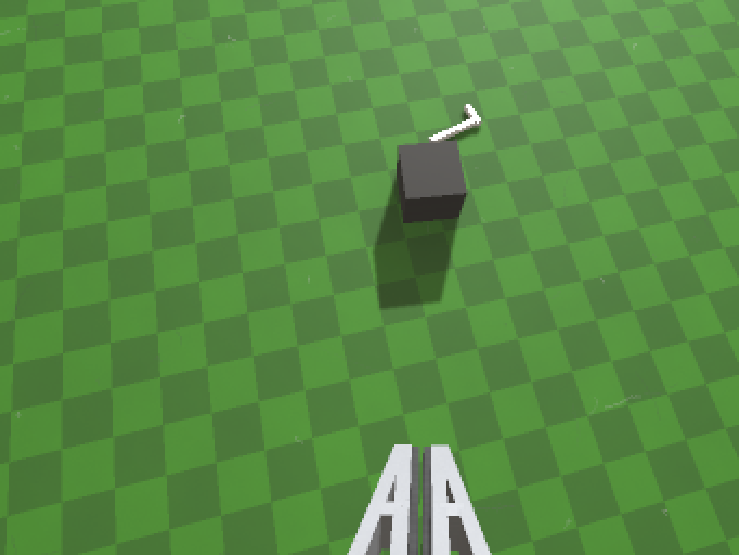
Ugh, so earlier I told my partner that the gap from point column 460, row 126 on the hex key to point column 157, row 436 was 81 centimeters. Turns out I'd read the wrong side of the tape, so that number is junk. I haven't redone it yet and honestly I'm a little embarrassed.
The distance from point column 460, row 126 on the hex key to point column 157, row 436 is 21.8 centimeters.
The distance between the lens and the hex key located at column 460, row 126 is 29.9 centimeters.
